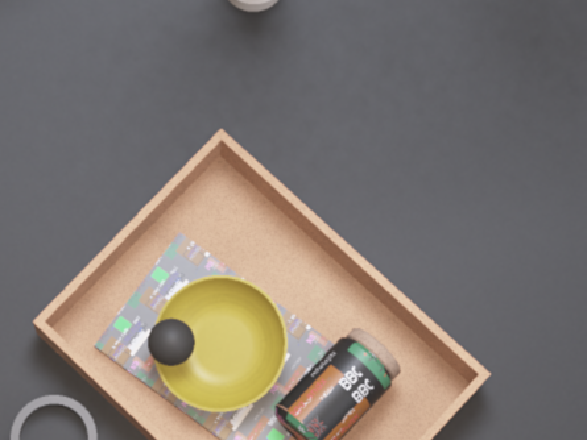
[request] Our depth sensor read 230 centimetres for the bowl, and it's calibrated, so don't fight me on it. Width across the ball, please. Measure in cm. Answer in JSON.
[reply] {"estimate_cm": 5}
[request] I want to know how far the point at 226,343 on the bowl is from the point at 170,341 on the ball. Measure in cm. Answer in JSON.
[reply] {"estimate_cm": 8}
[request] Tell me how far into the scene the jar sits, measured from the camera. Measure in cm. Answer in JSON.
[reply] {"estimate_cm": 223}
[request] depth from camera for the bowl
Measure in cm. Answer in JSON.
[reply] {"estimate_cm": 230}
